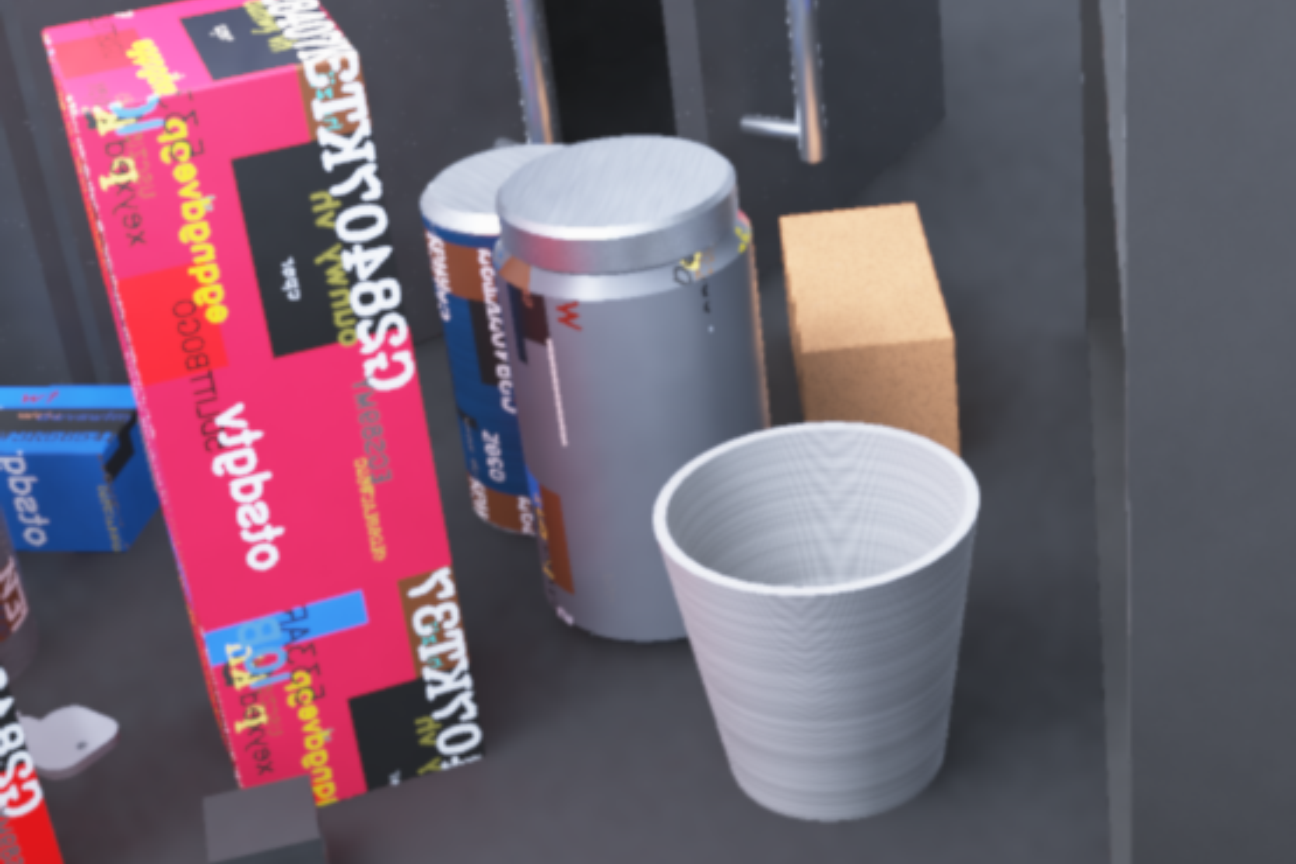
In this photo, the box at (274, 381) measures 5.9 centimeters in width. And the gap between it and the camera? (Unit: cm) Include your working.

Real span: about 5.9 cm (as stated)
Edges: (144, 427), (411, 360)
Span in pixels = sqrt((411 - 144)^2 + (427 - 360)^2) = 275 px
Focal length: about 2290 px
Distance from the camera = focal length * real span / span in pixels = 2290 * 5.9 / 275 = 49.1 cm
